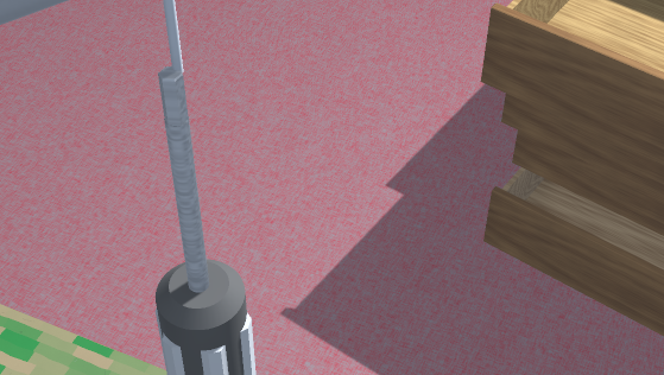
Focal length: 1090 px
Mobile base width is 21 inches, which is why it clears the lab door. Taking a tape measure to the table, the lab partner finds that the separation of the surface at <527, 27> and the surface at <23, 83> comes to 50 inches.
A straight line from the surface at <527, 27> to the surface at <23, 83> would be 50 inches long.
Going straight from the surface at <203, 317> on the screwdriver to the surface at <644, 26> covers 54.5 inches.
